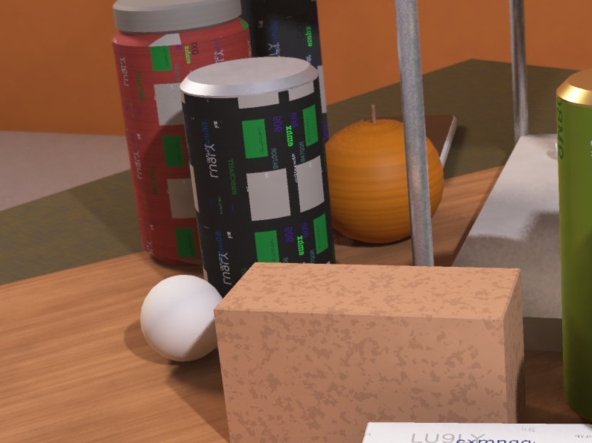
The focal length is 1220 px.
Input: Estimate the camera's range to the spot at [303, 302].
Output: 46.6 centimeters
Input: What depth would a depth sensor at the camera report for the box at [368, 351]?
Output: 45.6 centimeters
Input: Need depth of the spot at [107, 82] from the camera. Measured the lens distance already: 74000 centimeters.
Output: I think there's been a mix-up: it looks like 415.8 centimeters, not 74000 centimeters.
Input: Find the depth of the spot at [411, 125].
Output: 52.1 centimeters
